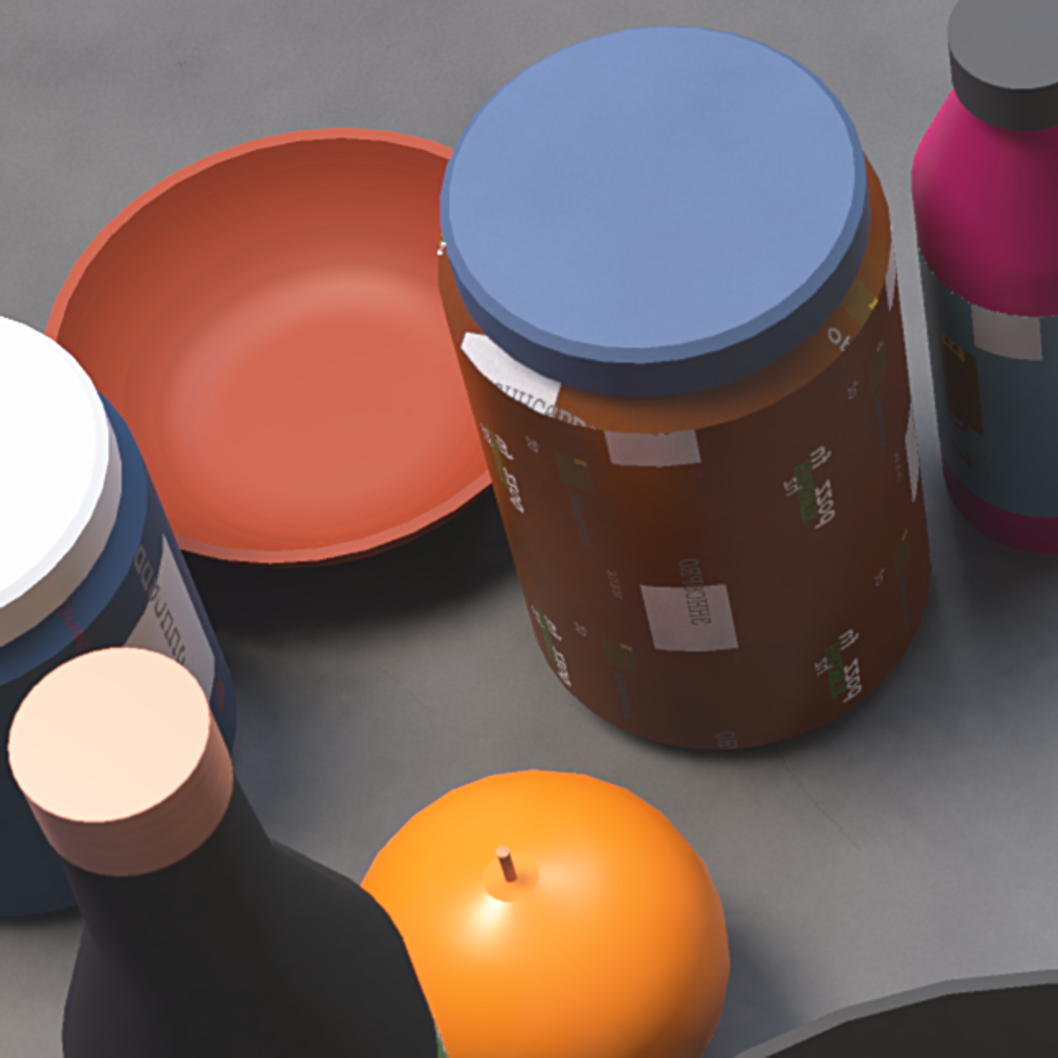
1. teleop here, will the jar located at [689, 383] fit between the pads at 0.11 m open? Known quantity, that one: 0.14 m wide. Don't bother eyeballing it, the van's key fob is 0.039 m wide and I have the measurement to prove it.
No.
